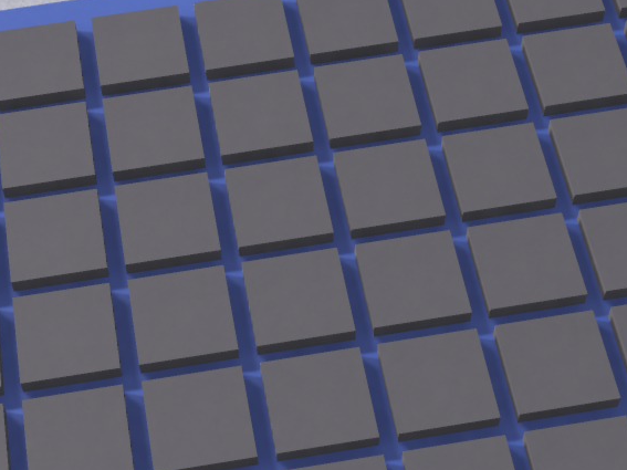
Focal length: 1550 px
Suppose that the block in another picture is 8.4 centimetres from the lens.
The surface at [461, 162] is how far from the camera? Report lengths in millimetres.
266 millimeters.

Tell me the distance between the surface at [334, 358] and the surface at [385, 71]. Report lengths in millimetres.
59 millimeters.

